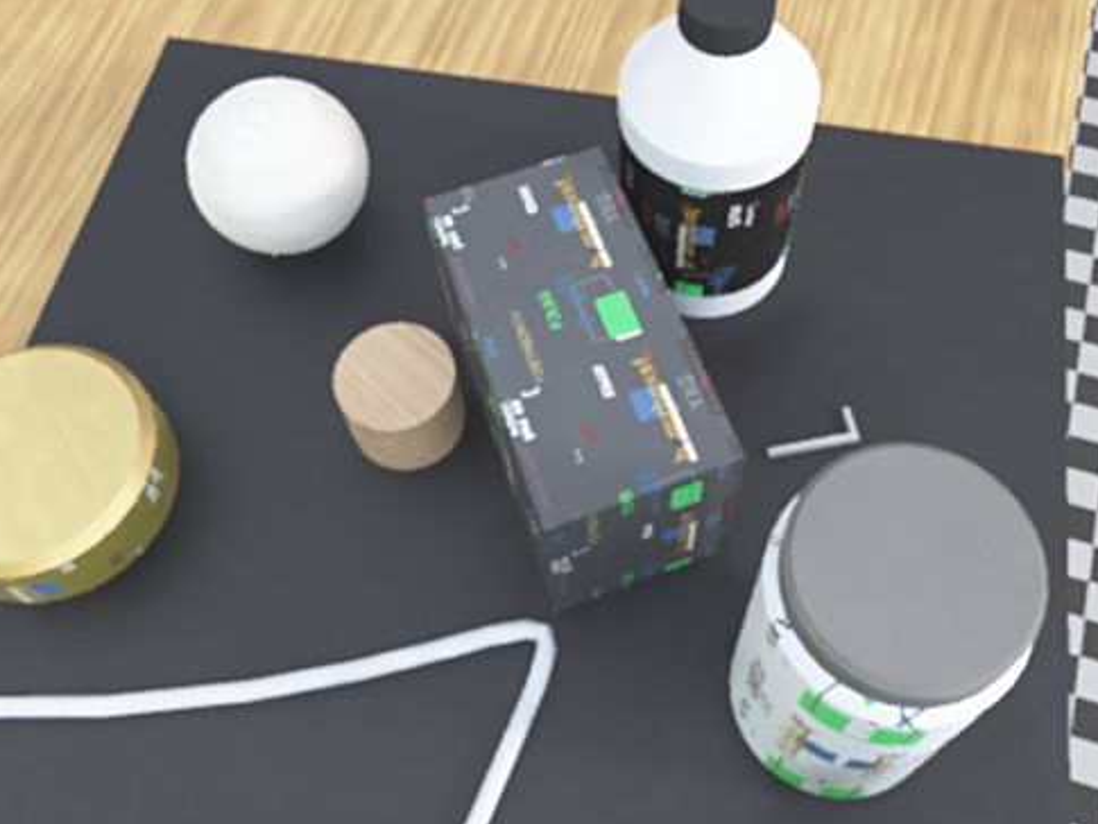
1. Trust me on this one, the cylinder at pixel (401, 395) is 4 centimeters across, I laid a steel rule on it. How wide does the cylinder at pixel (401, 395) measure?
4 centimeters.
